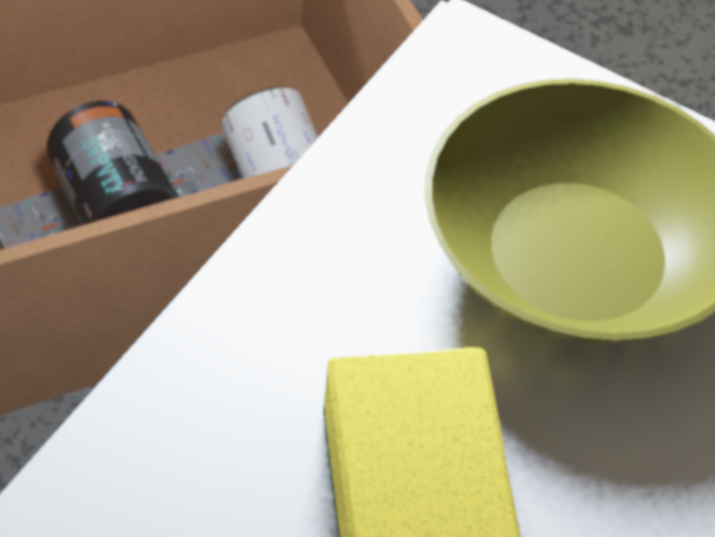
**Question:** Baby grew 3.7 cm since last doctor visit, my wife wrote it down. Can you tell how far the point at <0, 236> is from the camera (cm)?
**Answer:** 130.7 cm

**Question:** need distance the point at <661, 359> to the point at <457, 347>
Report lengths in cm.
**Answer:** 7.9 cm

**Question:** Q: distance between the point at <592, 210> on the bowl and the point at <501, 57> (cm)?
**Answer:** 9.5 cm

